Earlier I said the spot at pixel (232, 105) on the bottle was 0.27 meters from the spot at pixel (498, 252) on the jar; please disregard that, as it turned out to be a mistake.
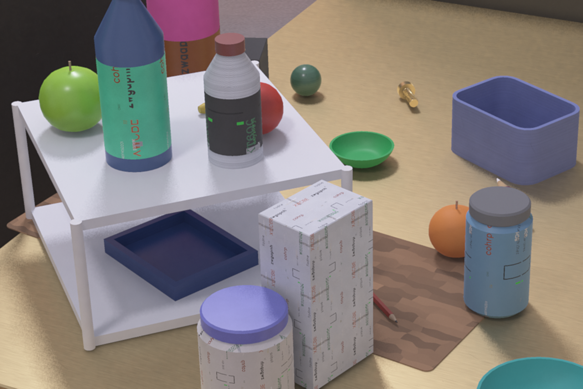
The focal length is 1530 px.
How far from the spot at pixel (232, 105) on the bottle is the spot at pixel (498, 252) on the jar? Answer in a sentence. Going straight from the spot at pixel (498, 252) on the jar to the spot at pixel (232, 105) on the bottle covers 0.3 meters.
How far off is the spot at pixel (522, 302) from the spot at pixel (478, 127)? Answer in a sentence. The Euclidean distance from the spot at pixel (478, 127) to the spot at pixel (522, 302) measures 0.34 meters.
